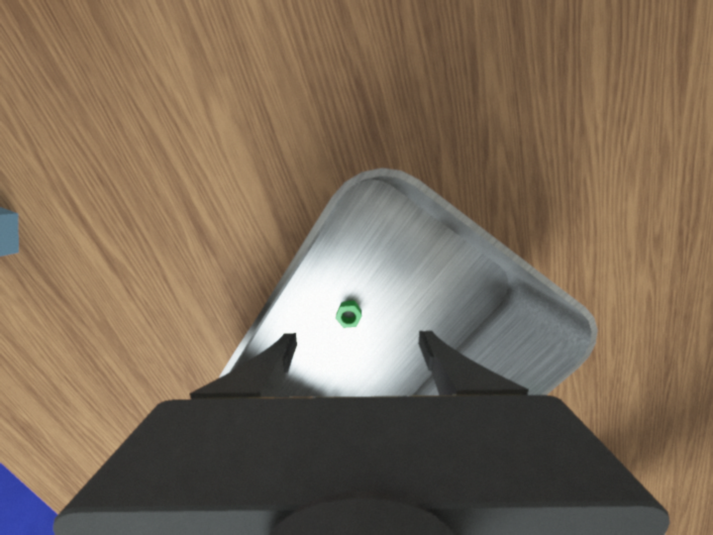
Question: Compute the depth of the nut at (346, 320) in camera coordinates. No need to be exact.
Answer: 8 inches

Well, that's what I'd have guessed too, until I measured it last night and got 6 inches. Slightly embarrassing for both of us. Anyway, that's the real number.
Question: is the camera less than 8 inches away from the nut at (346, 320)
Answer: yes

